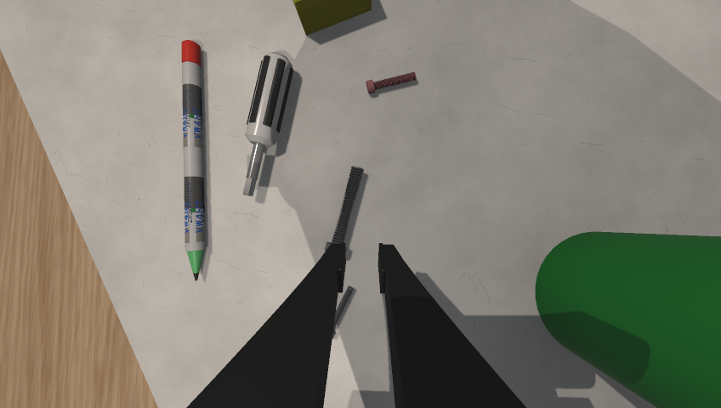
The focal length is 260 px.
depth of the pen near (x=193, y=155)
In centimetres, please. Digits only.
15.6
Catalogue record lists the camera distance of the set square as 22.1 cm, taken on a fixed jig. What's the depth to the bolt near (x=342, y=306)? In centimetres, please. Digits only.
15
